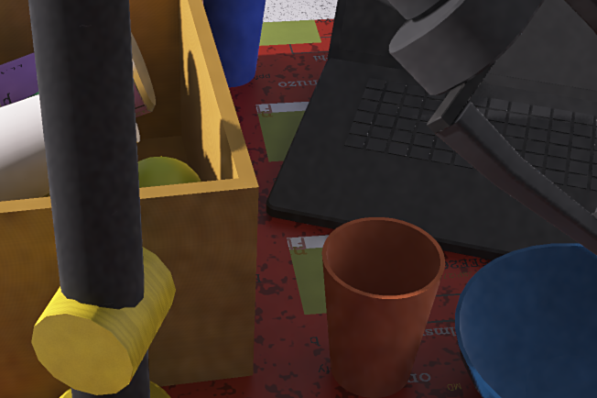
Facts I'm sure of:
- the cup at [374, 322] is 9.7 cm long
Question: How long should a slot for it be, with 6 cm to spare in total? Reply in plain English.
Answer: Going by the figure you gave, it's 15.7 cm.

